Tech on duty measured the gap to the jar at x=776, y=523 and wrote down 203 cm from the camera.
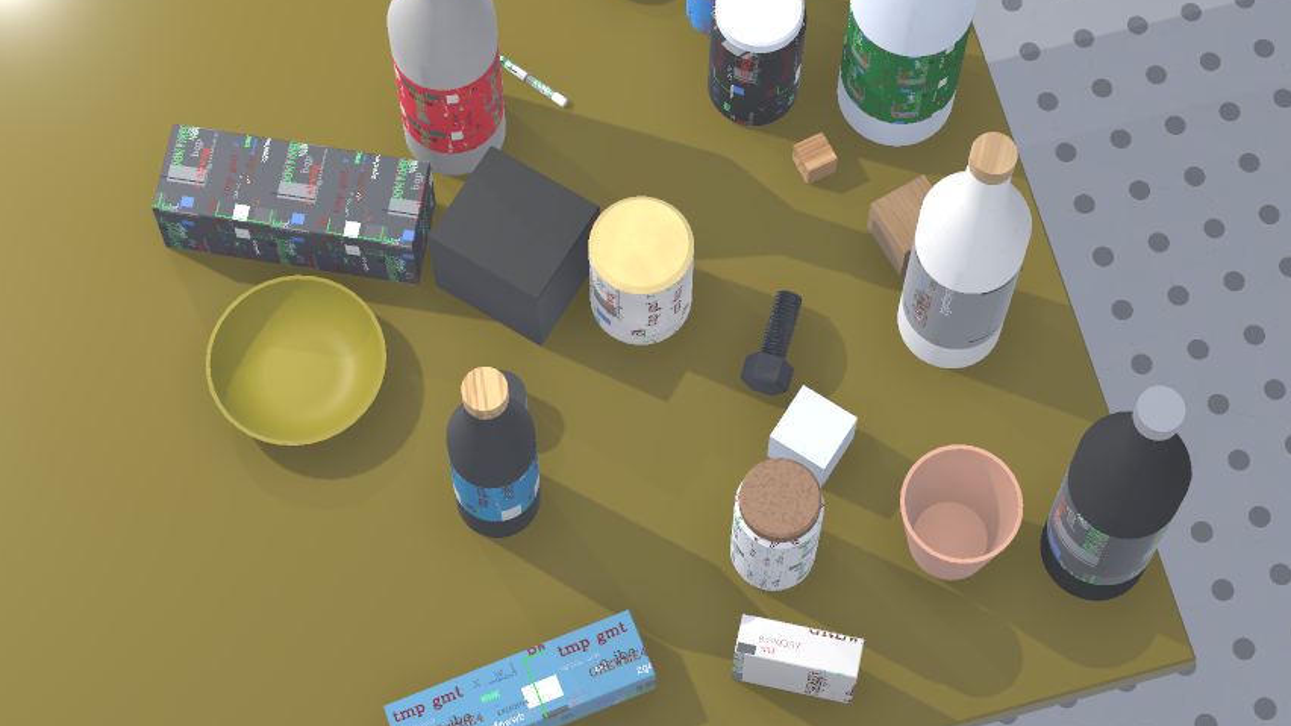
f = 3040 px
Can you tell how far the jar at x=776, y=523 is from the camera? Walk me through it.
Depth ≈ 203.0 cm (given)
Answer: 203.0 cm
